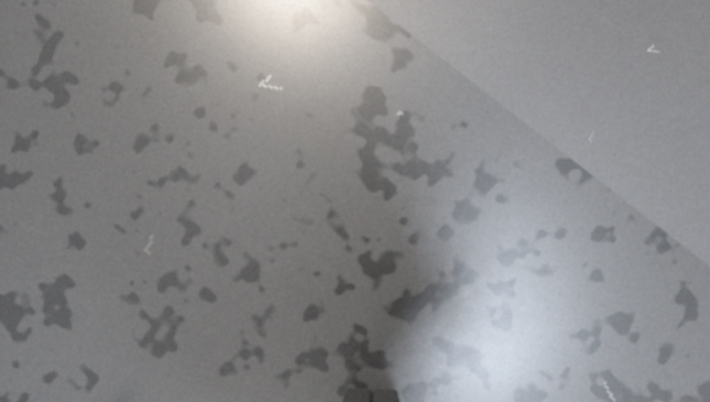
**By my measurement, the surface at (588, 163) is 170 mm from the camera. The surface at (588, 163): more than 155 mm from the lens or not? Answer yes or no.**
yes

